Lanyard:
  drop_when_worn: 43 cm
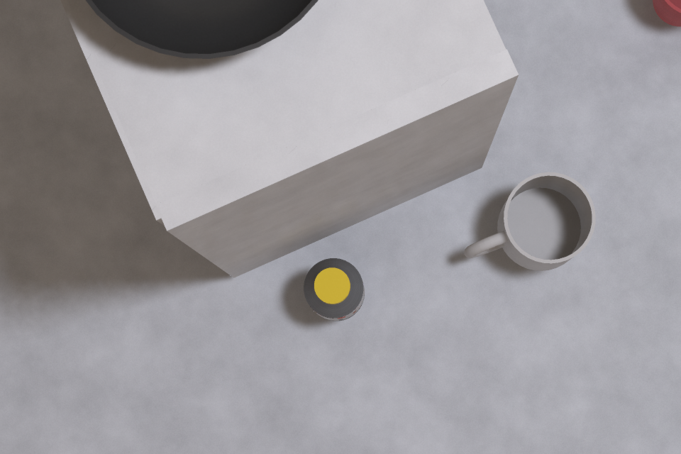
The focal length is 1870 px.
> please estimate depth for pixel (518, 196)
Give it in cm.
166.8
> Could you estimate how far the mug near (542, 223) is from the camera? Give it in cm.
166.5
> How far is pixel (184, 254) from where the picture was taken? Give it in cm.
167.6
